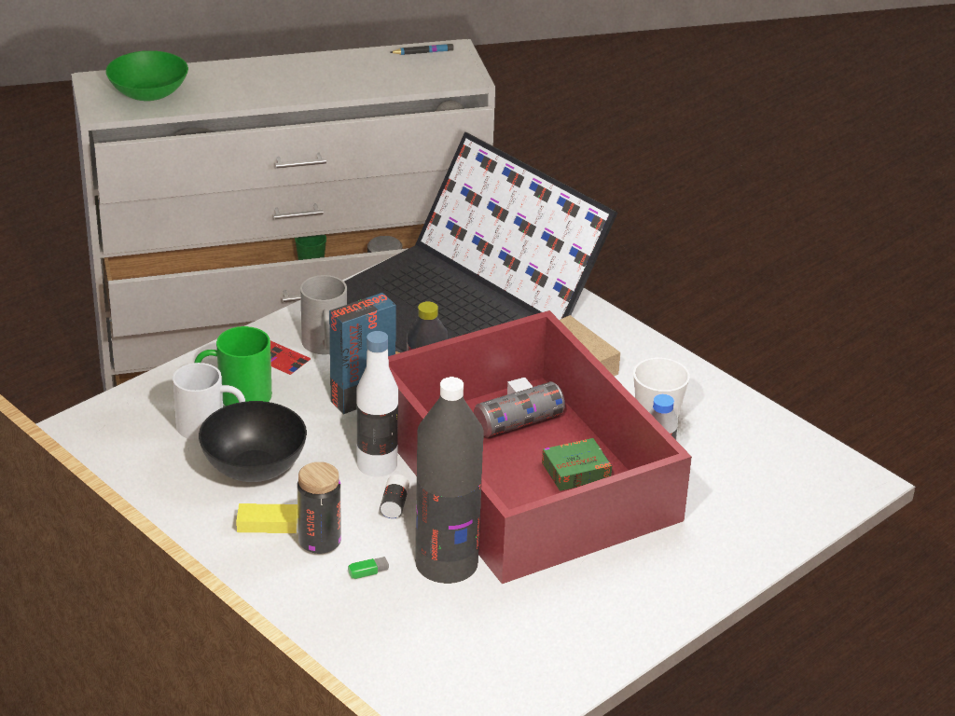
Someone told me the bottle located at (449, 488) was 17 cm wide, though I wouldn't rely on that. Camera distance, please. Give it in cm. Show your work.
Physical size ~ 8.5 cm
Edges: (417, 479), (480, 481)
Apparent size = sqrt((480 - 417)**2 + (481 - 479)**2) = 63 px
Focal length ~ 2000 px
Distance from the camera = focal length * physical size / apparent size = 2000 * 8.5 / 63 = 269.8 cm
